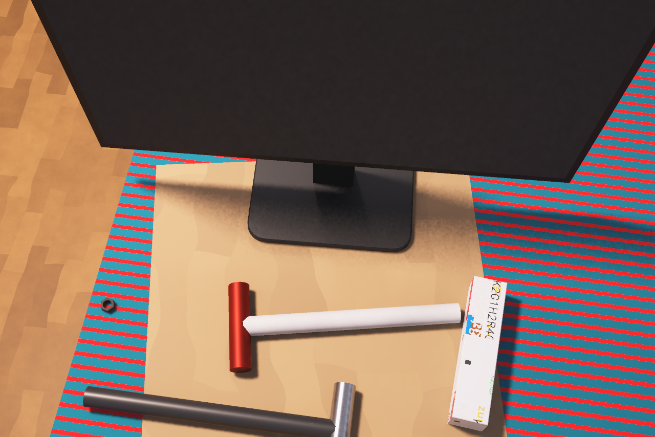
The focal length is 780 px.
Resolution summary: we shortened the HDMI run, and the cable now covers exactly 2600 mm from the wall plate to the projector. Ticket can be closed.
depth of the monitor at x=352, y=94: 859 mm
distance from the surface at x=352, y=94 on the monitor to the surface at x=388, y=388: 361 mm
